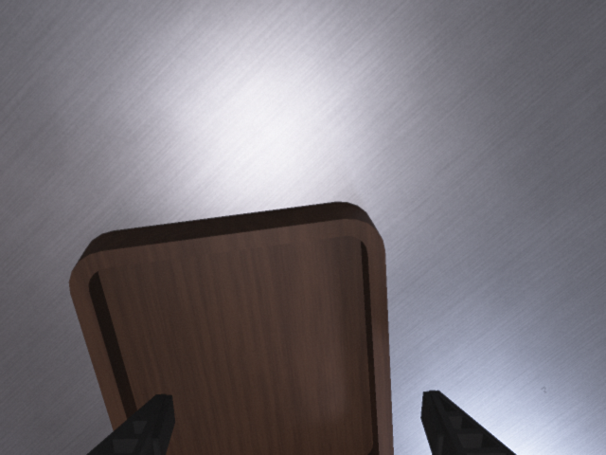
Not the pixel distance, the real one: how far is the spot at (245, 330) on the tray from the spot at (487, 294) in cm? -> 7.3
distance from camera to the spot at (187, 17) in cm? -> 12.5
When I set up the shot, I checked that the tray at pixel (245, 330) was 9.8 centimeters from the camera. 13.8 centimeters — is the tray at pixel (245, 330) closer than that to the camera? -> Yes.
